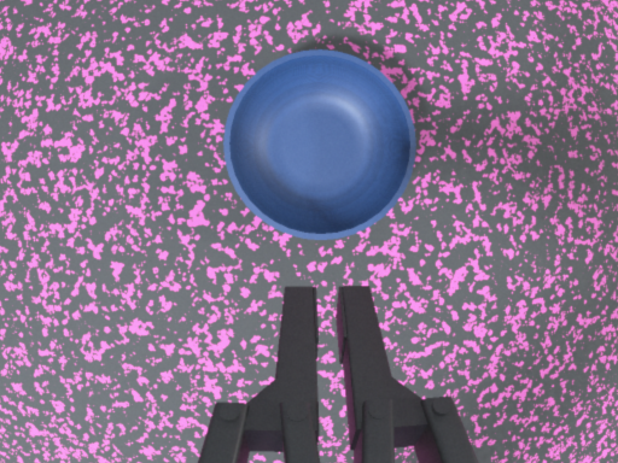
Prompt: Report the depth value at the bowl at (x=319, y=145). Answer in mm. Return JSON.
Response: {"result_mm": 230}

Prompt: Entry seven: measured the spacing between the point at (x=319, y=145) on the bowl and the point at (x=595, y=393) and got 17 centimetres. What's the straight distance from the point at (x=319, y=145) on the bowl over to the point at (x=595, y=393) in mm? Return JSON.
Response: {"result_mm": 170}

